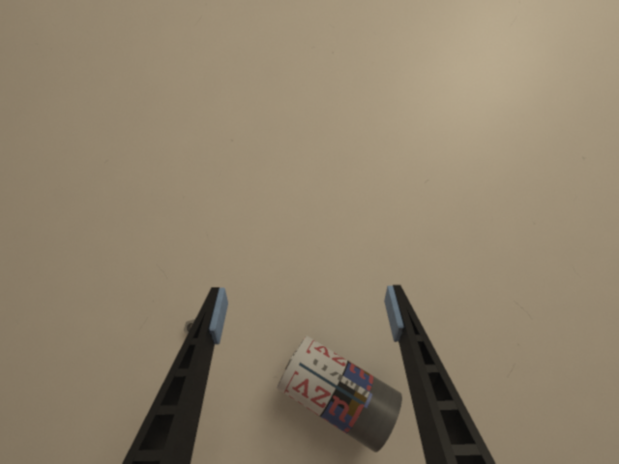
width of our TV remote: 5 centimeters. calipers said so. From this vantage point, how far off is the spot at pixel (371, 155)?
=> 23 centimeters
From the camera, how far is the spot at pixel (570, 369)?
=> 19.4 centimeters
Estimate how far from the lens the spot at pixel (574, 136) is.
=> 21.7 centimeters
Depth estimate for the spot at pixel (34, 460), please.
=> 22 centimeters
